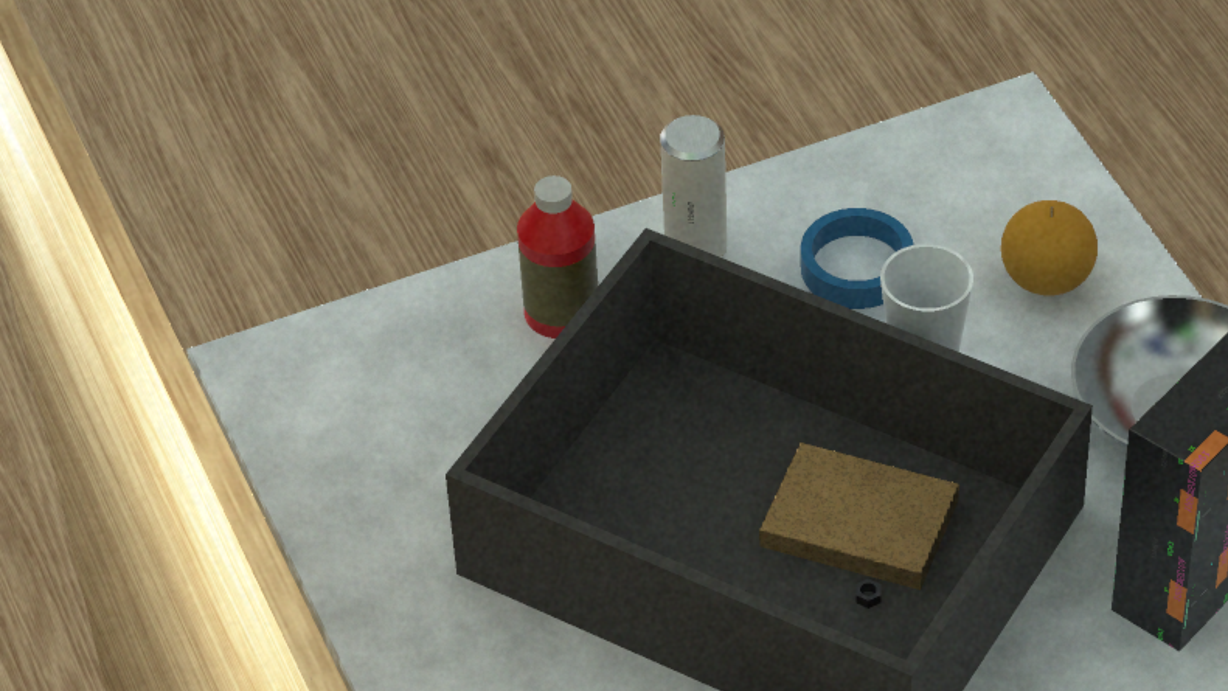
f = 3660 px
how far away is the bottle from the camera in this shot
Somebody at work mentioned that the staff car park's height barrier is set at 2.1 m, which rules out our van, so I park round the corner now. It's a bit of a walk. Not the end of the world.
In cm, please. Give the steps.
True size ≈ 6.0 cm
Edge pixels: (521, 259), (595, 253)
Size in pixels = sqrt((595 - 521)^2 + (259 - 253)^2) = 74 px
Depth = focal length * true size / size in pixels = 3660 * 6.0 / 74 = 296.8 cm
